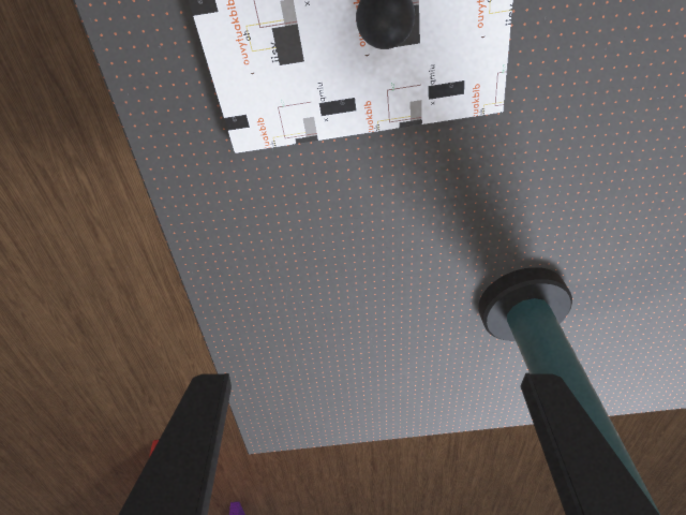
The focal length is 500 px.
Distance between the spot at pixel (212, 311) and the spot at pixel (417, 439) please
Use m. roughly 1.73 metres
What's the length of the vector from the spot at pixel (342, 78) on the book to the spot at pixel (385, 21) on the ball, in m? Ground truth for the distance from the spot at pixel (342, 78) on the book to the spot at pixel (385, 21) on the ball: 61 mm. You said it's 0.061 metres.
